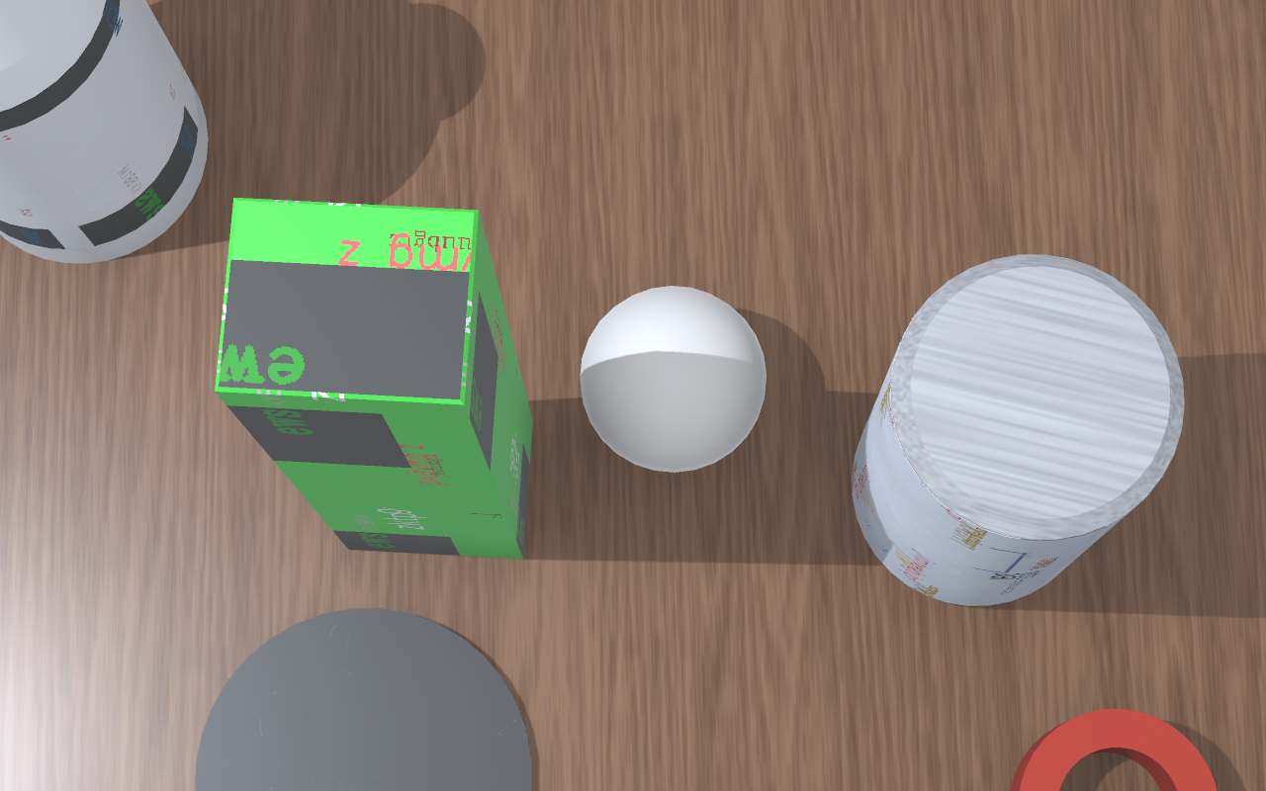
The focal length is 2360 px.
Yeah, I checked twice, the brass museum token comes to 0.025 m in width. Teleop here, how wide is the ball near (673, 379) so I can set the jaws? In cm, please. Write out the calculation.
Depth ≈ 61.9 cm
Edge pixels: (584, 349), (760, 408)
Size in pixels = √((760 - 584)² + (408 - 349)²) = 186 px
Real size = depth × size in pixels / focal length = 61.9 × 186 / 2360 = 4.9 cm
